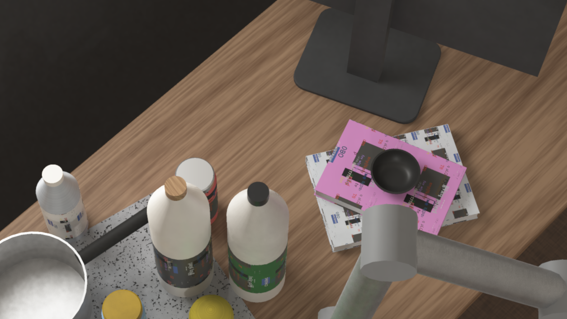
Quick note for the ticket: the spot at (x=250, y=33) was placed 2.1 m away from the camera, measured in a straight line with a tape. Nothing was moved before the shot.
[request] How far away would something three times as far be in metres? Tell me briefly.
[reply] That would be 6.3 m.
